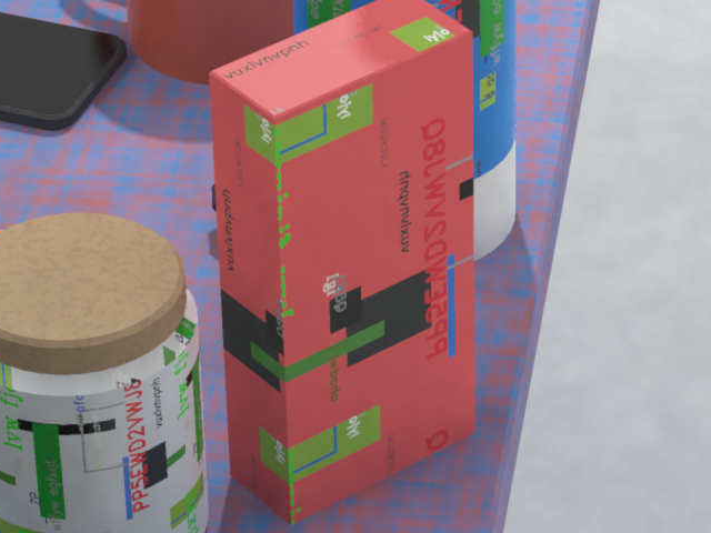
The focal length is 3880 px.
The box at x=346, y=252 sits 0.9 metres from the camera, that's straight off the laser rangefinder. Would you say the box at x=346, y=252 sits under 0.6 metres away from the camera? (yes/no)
No
